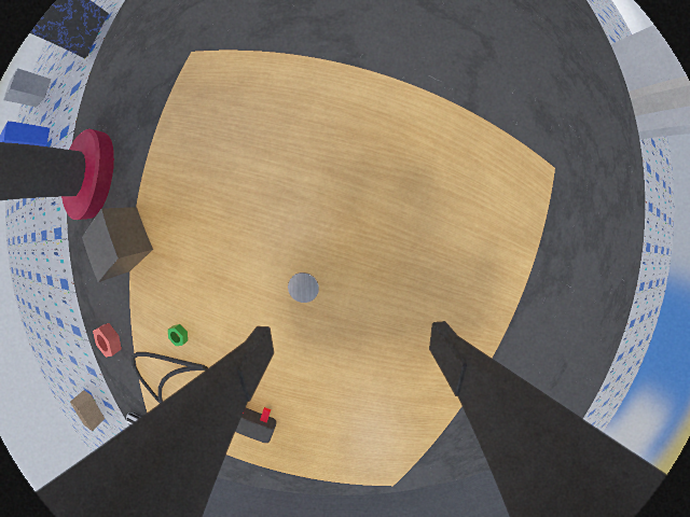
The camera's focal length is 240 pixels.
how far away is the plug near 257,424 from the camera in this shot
~0.164m
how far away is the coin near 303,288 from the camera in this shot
~0.155m
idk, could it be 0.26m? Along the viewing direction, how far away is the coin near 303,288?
~0.155m
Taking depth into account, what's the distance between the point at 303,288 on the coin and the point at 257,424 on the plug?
~0.133m
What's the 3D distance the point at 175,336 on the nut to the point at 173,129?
~0.167m
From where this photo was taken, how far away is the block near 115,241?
~0.113m
